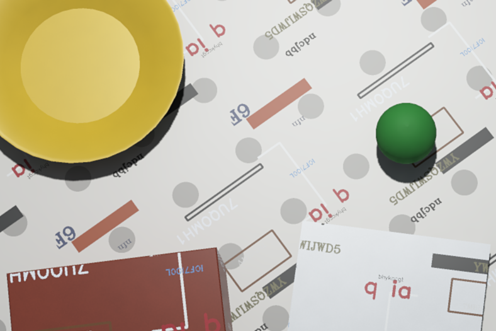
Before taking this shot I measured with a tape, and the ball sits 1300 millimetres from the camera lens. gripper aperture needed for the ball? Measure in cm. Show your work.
Depth = 130.0 cm (your figure)
Opposite edges: (376, 133), (436, 133)
Size in pixels = 436 - 376 = 60 px
Focal length ≈ 1540 px
Actual size = depth × size in pixels / focal length = 130.0 × 60 / 1540 = 5.1 cm
